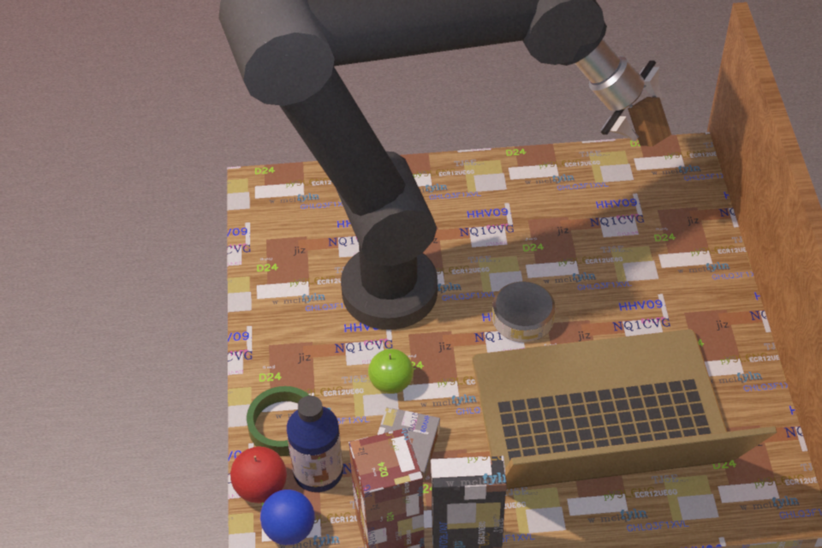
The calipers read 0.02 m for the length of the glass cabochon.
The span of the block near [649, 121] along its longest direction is 0.06 m.
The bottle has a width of 0.06 m.
